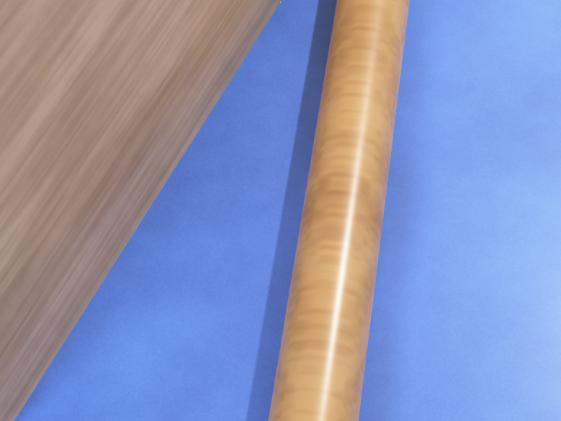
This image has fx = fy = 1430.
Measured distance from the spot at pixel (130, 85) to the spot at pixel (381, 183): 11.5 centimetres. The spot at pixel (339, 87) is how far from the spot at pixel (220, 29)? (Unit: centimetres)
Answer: Straight line: 6.1 centimetres.
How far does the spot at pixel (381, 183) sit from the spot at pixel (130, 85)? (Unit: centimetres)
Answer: I get 11.5 centimetres.
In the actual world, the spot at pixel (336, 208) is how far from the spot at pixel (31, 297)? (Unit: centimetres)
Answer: 13 centimetres
